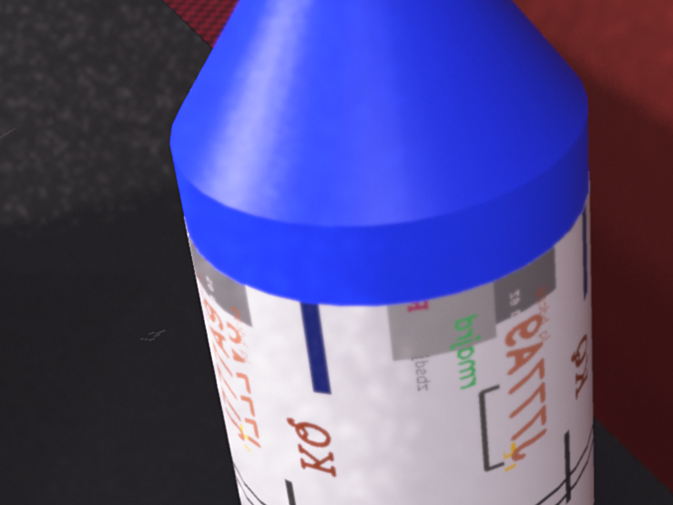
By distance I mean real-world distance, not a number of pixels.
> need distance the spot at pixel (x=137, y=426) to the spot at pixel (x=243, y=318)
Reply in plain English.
The distance from the spot at pixel (x=137, y=426) to the spot at pixel (x=243, y=318) is 102 mm.
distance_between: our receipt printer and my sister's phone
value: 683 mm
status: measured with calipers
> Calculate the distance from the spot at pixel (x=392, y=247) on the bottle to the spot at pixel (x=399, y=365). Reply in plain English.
Taking depth into account, the spot at pixel (x=392, y=247) on the bottle and the spot at pixel (x=399, y=365) are 20 mm apart.
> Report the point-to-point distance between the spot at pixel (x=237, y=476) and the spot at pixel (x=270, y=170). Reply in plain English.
The straight-line distance between the spot at pixel (x=237, y=476) and the spot at pixel (x=270, y=170) is 69 mm.
